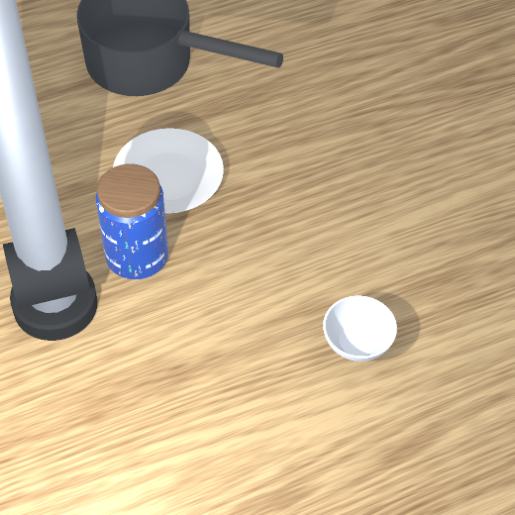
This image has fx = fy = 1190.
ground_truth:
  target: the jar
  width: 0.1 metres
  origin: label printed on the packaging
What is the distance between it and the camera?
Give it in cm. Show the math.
Physical size = 10.0 cm (as stated)
Edge pixels: (100, 225), (164, 218)
Apparent size = √((164 - 100)² + (225 - 218)²) = 64 px
Depth = focal length × physical size / apparent size = 1190 × 10.0 / 64 = 185.9 cm
